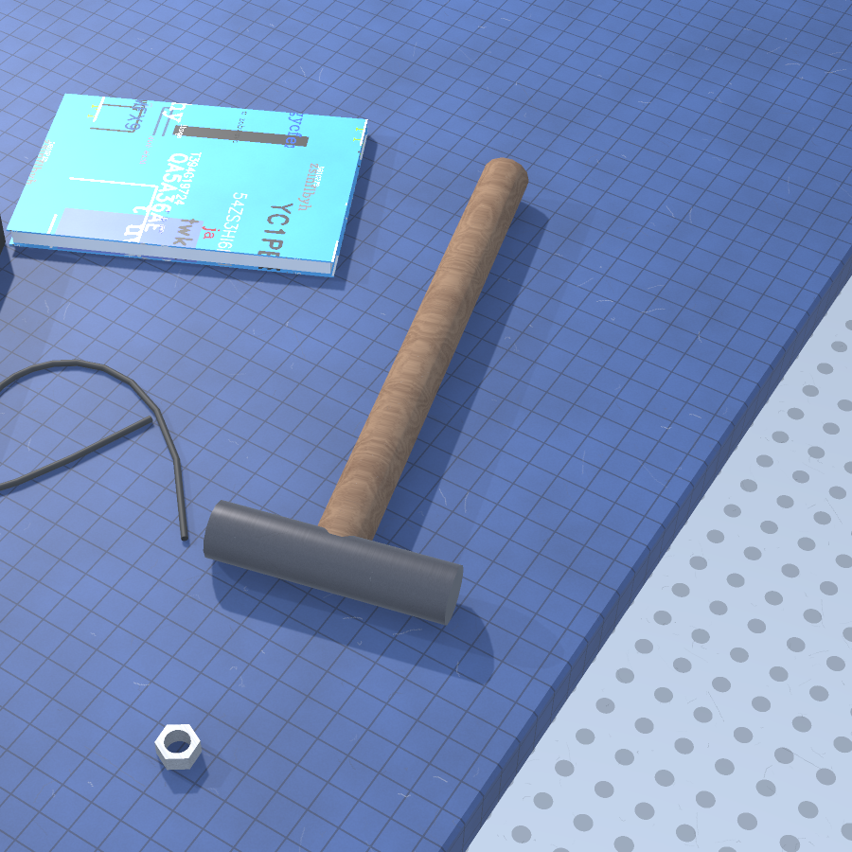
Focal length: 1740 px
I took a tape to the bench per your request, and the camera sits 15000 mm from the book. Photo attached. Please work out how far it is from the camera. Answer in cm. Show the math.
15000 mm can't be right, so I'll go by the picture.
Actual size ≈ 17.5 cm
Edges: (34, 167), (352, 198)
Size in pixels = √((352 - 34)² + (198 - 167)²) = 320 px
Depth = focal length · actual size / size in pixels = 1740 · 17.5 / 320 = 95.2 cm
